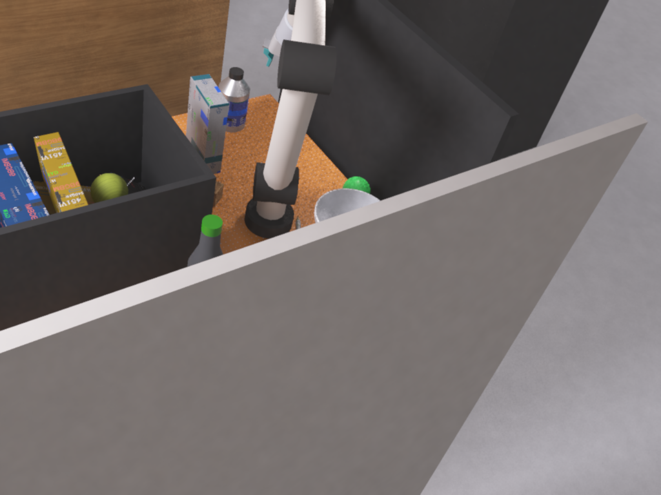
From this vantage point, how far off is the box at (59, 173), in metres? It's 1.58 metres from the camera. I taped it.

It's 1.58 metres away.

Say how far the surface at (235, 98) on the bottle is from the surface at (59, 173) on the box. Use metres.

Straight line: 0.64 metres.

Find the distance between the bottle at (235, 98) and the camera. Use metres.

The camera is 2.09 metres from the bottle at (235, 98).

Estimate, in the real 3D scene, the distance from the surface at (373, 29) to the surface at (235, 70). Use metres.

Straight line: 0.4 metres.

